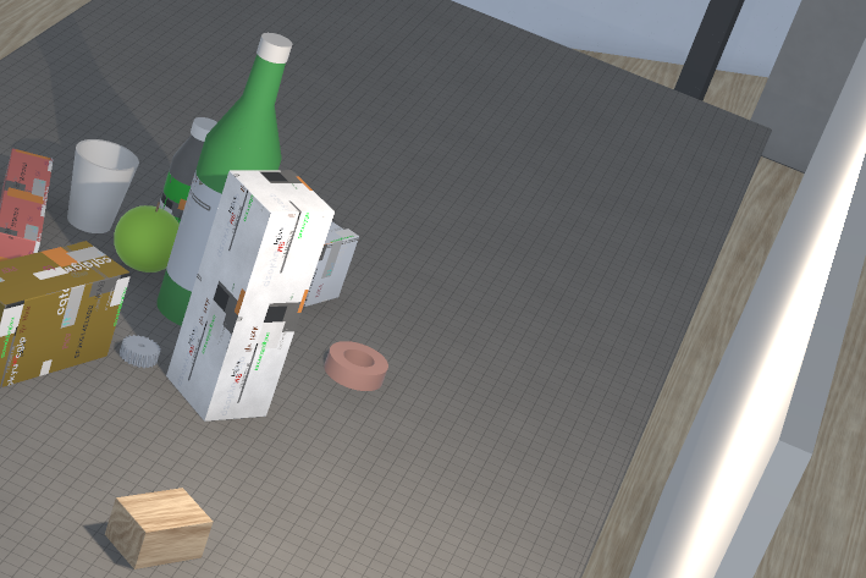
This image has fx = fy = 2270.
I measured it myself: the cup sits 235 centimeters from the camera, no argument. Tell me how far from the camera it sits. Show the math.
Depth = 235.0 cm (given)
Answer: 235.0 cm
